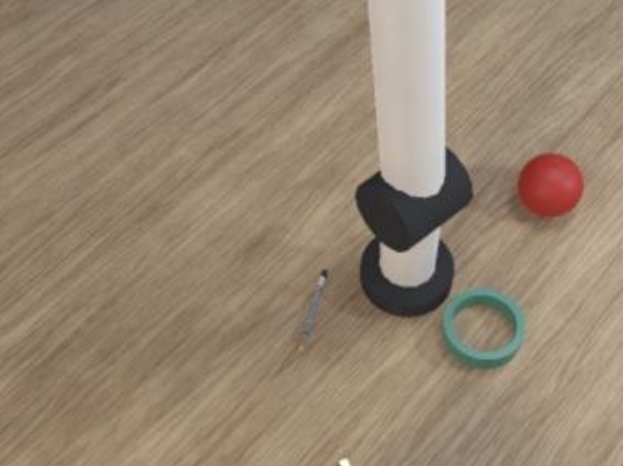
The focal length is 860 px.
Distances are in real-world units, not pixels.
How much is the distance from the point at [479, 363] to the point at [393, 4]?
about 44.7 cm
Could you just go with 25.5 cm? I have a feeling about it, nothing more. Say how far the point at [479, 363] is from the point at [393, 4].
about 44.7 cm
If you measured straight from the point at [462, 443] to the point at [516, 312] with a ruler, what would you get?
about 16.8 cm
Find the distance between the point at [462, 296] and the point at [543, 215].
about 16.4 cm
